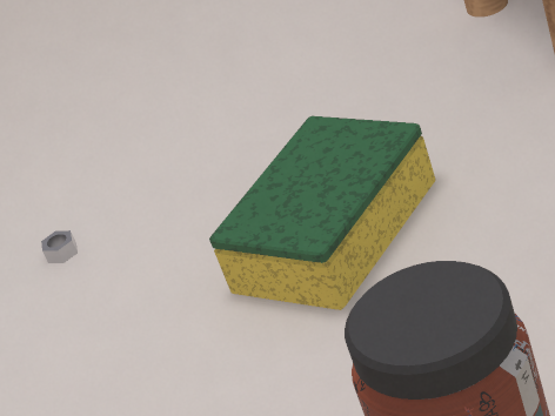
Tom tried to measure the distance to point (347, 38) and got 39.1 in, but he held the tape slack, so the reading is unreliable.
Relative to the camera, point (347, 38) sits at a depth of 36.2 in.
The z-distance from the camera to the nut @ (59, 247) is 32.3 in.
